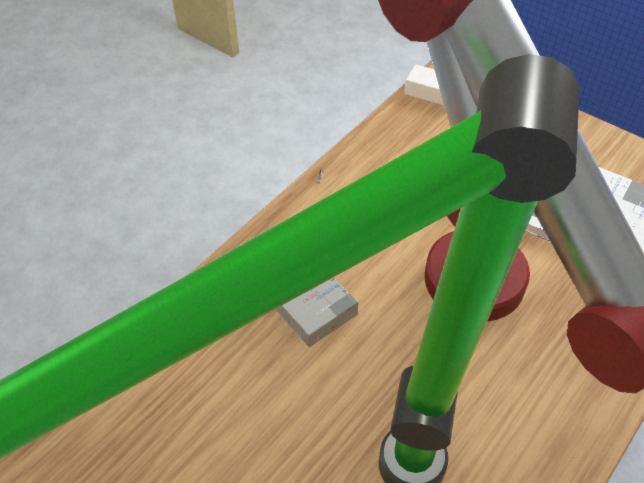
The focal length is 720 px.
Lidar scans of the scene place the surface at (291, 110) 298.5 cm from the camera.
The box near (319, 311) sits 108.9 cm from the camera.
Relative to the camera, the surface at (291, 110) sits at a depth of 298.5 cm.
